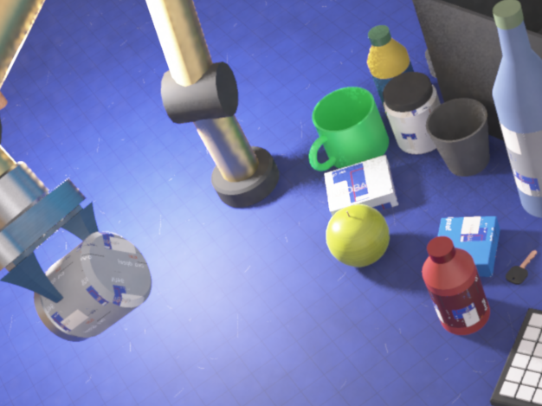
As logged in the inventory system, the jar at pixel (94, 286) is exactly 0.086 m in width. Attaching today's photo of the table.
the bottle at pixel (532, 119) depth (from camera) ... 1.228 m
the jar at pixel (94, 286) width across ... 0.086 m
